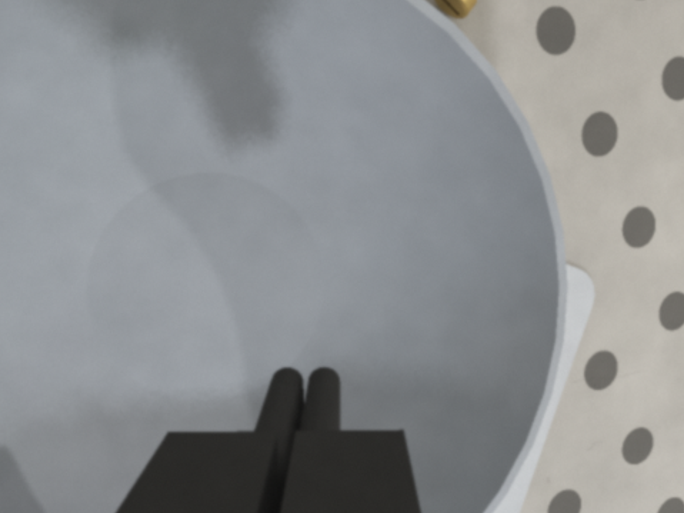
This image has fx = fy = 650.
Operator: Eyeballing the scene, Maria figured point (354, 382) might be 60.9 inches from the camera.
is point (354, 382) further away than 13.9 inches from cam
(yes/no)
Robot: No
